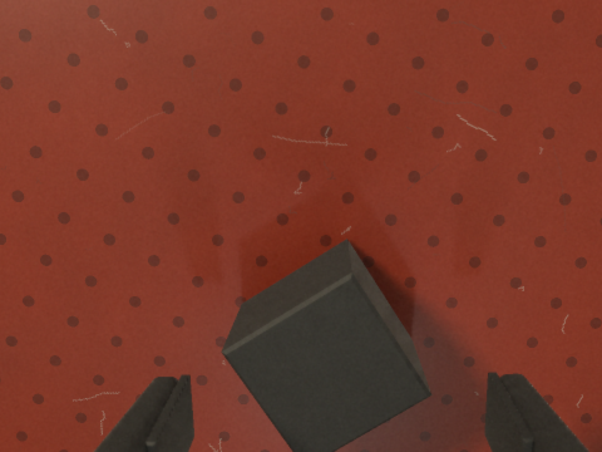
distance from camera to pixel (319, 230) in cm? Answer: 17.8 cm, roughly.
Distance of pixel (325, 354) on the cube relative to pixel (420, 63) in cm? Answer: 8.5 cm
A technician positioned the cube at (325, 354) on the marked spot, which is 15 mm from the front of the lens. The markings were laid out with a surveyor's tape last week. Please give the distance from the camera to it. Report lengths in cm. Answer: About 14.6 cm, going by the photo. Is 15 mm a typo?
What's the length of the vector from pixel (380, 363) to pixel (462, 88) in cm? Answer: Roughly 8.1 cm in a straight line.
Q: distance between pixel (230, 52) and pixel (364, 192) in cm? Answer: Straight line: 5.5 cm.
